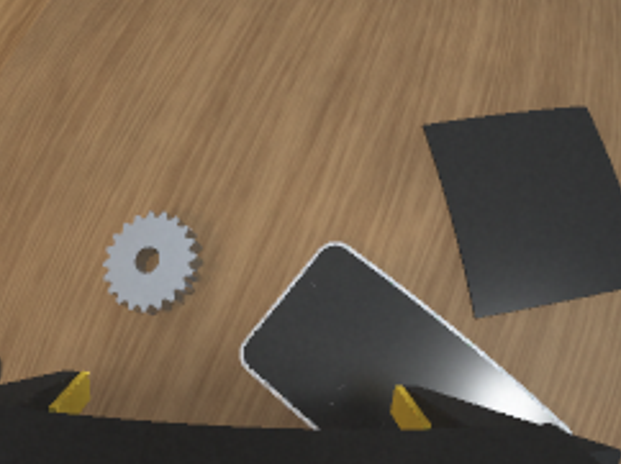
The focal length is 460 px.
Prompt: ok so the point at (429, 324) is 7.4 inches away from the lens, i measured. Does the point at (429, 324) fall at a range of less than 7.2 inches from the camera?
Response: no

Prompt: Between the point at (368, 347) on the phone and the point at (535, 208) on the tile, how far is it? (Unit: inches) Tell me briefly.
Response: 4.1 inches

